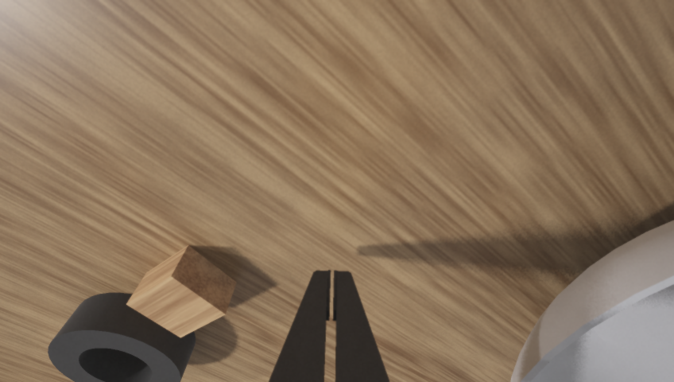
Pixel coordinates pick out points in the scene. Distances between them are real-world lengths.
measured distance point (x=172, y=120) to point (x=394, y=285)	10.6 cm
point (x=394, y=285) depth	14.8 cm
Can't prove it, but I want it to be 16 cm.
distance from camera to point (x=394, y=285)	14.8 cm
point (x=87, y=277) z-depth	15.1 cm
